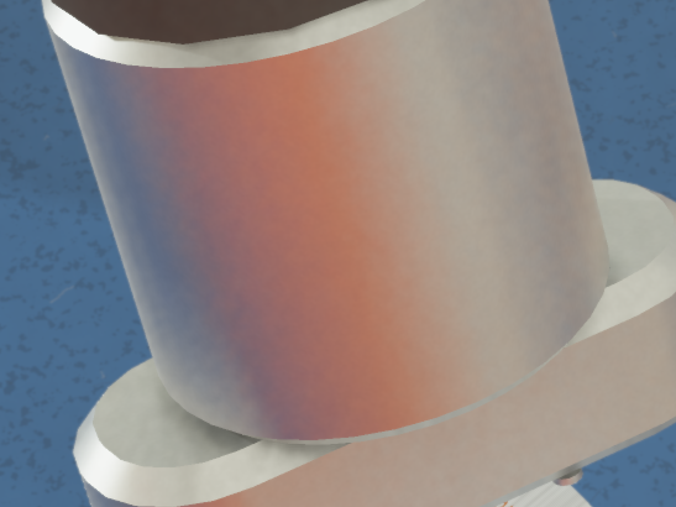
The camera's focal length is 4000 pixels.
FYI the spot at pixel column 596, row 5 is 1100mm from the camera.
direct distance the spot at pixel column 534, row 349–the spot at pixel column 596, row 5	501mm
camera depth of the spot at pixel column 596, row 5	1100mm
